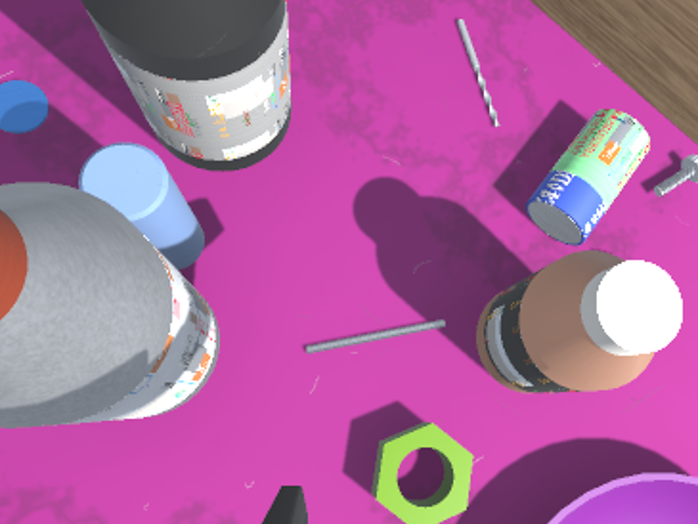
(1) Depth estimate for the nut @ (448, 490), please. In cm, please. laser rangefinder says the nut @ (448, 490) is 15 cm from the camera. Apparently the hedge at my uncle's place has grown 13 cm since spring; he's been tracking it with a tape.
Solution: 15 cm
